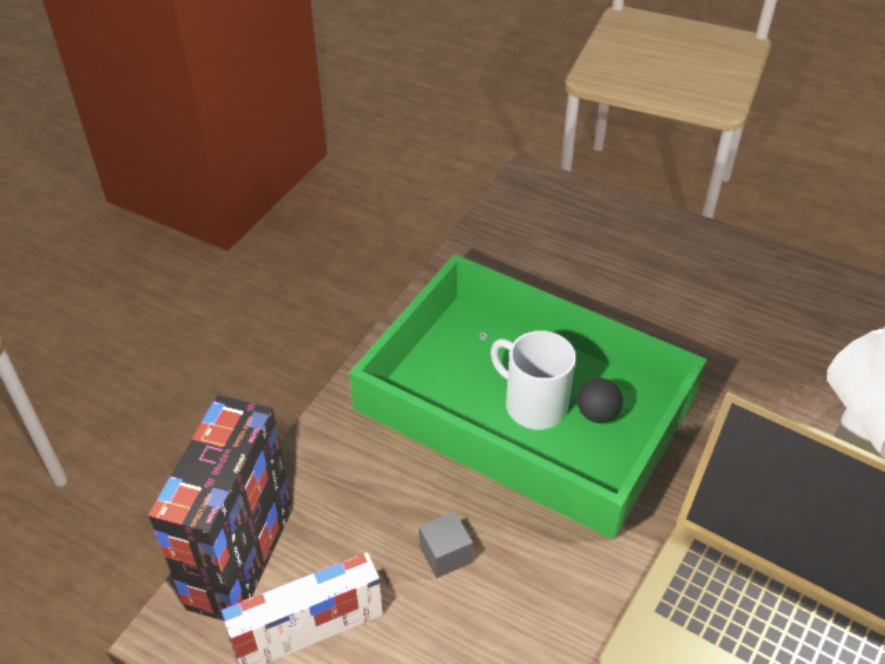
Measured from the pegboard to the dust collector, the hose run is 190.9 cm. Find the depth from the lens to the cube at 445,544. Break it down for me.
True span ≈ 5.6 cm
Edges: (424, 554), (468, 534)
Apparent span = √((468 - 424)² + (554 - 534)²) = 48 px
Focal length ≈ 1010 px
Depth = focal length · true span / apparent span = 1010 · 5.6 / 48 = 117.8 cm
